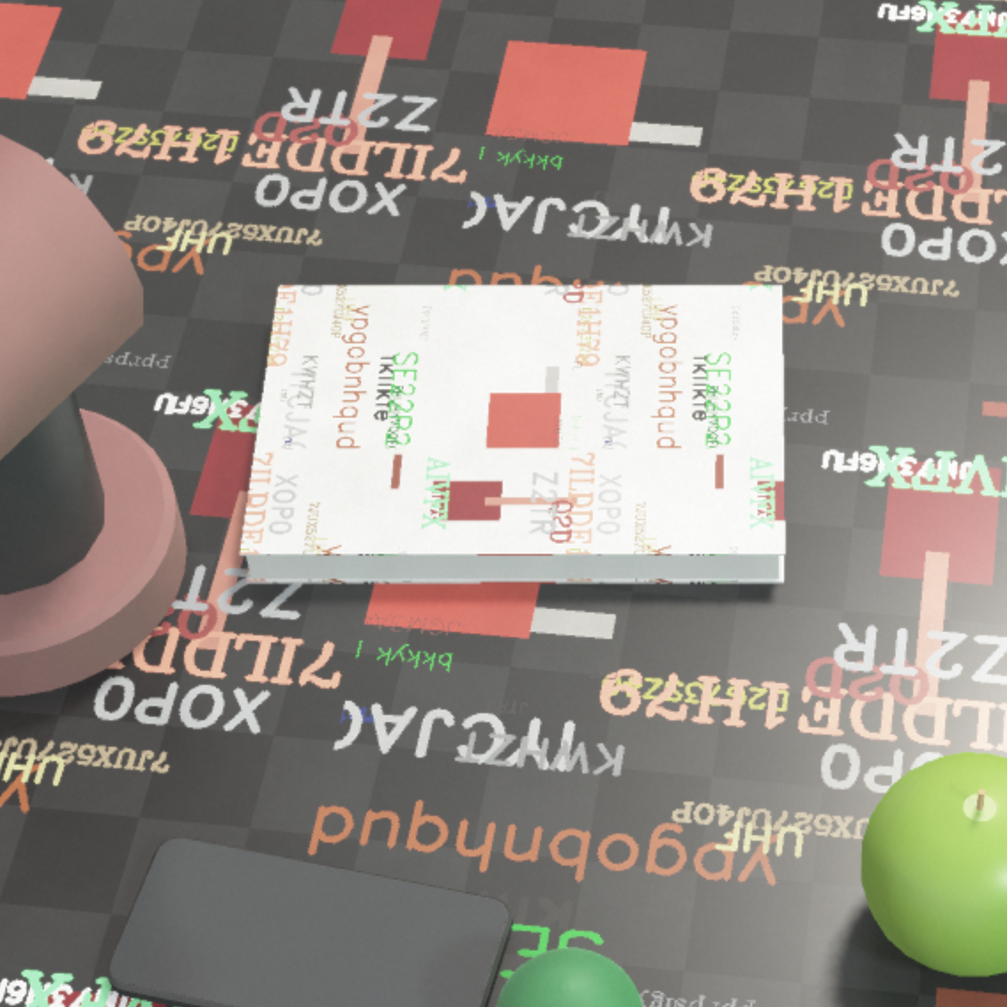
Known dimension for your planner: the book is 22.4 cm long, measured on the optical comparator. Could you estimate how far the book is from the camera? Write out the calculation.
Actual size ≈ 22.4 cm (as stated)
Endpoints: (257, 434), (783, 434)
Size in the image = 783 - 257 = 526 px
Focal length ≈ 2700 px
Depth = focal length · actual size / size in the image = 2700 · 22.4 / 526 = 115.0 cm
